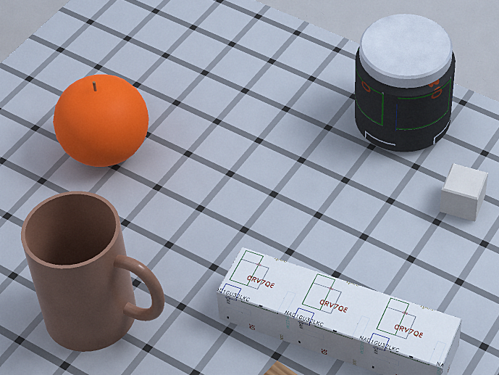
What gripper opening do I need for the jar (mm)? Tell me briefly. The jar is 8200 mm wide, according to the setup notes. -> About 86 mm, going by the photo. Is 8200 mm a typo?
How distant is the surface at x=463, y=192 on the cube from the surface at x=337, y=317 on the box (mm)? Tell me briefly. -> I'd say 170 mm.
